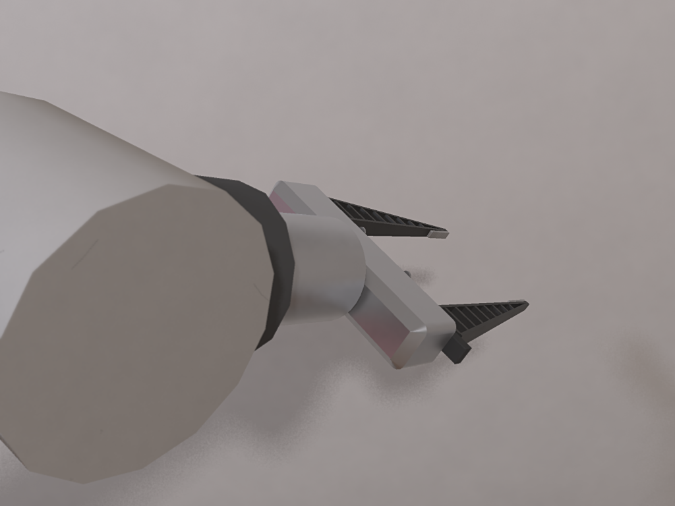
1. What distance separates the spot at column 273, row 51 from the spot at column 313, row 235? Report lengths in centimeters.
The segment joining the spot at column 273, row 51 and the spot at column 313, row 235 has a length of 29 cm.
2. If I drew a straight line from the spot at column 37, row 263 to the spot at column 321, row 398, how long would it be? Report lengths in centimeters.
From the spot at column 37, row 263 to the spot at column 321, row 398 it is 58 cm.
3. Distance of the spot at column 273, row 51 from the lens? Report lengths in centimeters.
Measured from the camera, the spot at column 273, row 51 is 54 cm away.
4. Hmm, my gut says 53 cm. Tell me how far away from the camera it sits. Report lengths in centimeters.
The distance from the camera to the spot at column 273, row 51 is 54 cm.
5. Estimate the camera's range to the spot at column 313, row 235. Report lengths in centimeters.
The camera sees the spot at column 313, row 235 at a depth of 29 cm.
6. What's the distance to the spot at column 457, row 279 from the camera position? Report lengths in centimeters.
The spot at column 457, row 279 has a depth from the camera of 66 cm.
